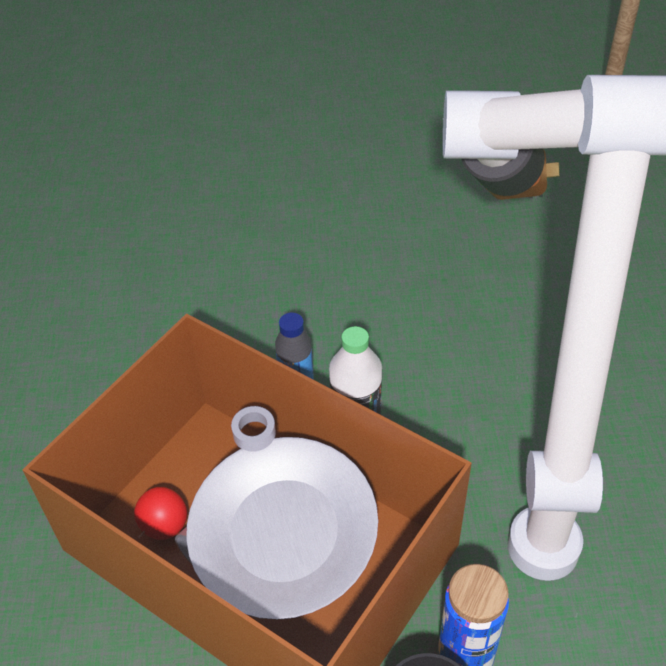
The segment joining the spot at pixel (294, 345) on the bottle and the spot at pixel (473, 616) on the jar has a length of 41.5 cm.
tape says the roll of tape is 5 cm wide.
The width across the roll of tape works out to 5 cm.
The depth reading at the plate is 107.1 cm.
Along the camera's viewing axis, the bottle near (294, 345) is 123.3 cm out.
